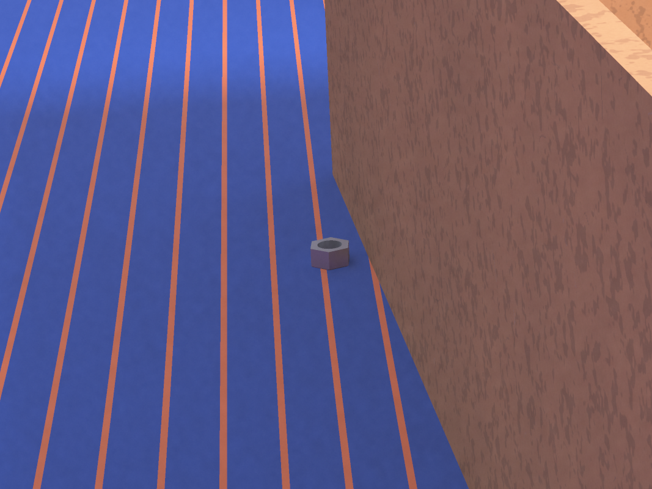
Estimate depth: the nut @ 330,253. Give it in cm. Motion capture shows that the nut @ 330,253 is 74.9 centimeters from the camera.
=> 74.9 centimeters.
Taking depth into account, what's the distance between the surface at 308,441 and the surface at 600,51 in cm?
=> ~24.9 centimeters.
